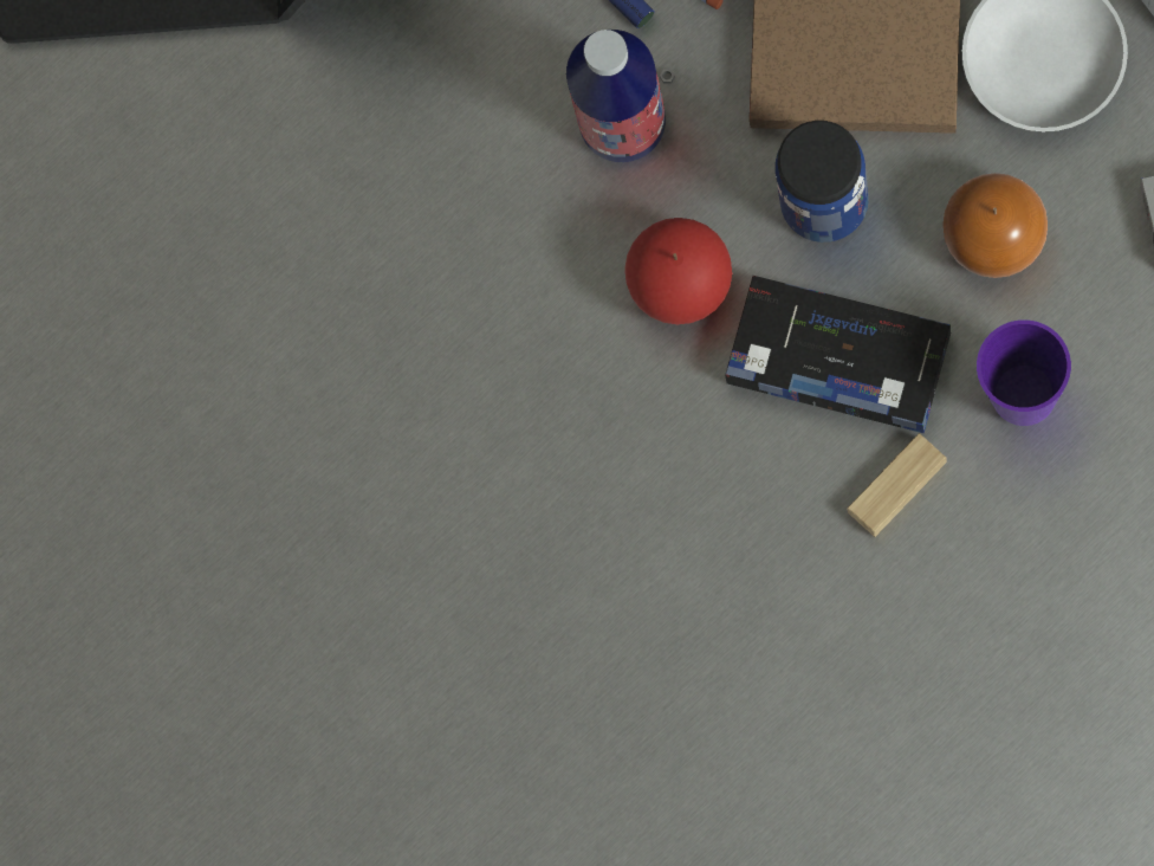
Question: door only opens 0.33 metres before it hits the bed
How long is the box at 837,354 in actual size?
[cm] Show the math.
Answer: Distance from the camera ≈ 441.1 cm
Edges: (738, 328), (938, 379)
Apparent size = sqrt((938 - 738)^2 + (379 - 328)^2) = 206 px
Focal length ≈ 6120 px
Real size = distance from the camera * apparent size / focal length = 441.1 * 206 / 6120 = 14.8 cm
